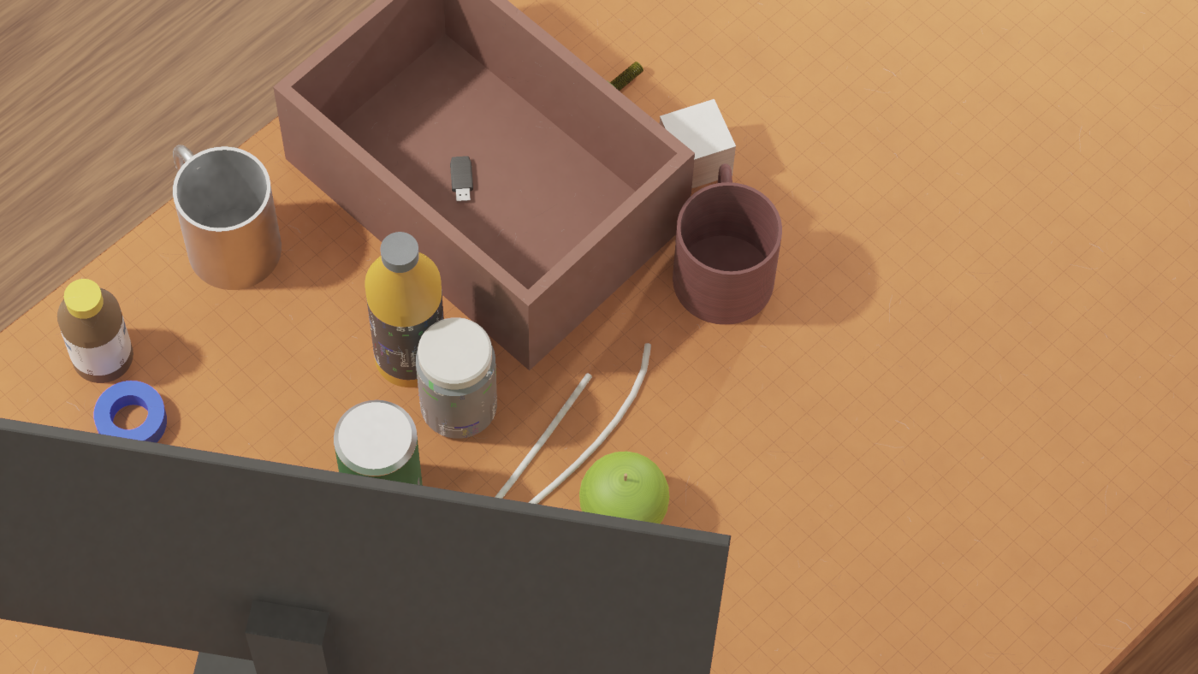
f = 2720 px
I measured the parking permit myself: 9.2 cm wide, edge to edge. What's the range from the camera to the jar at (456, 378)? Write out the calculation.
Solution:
Actual size ≈ 6.3 cm
Edge pixels: (417, 380), (495, 375)
Size in the image = √((495 - 417)² + (380 - 375)²) = 78 px
Distance from the camera = focal length × actual size / size in the image = 2720 × 6.3 / 78 = 219.7 cm
